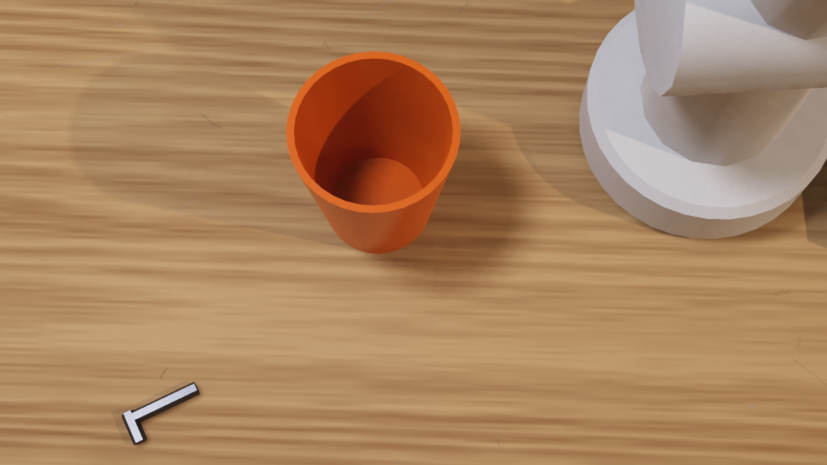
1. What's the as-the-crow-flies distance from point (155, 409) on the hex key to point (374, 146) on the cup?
14.9 cm.
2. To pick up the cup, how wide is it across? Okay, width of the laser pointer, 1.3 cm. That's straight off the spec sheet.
6.6 cm.
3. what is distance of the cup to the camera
56.7 cm.
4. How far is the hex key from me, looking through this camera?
53.9 cm.
